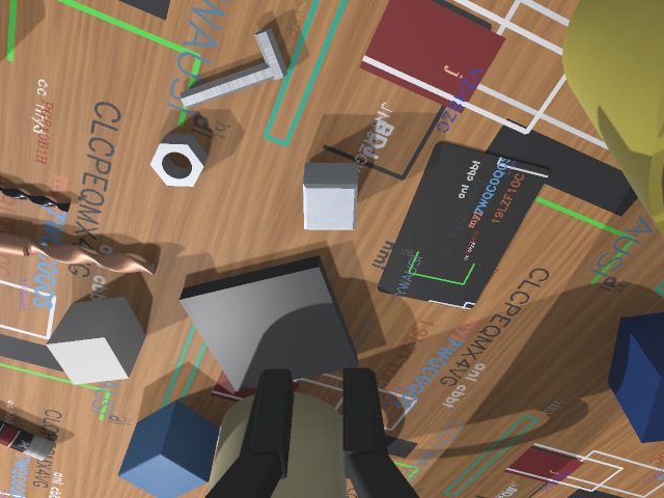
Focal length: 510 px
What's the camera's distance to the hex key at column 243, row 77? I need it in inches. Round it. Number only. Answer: 8
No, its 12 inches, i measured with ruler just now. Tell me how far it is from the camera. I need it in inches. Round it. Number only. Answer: 12
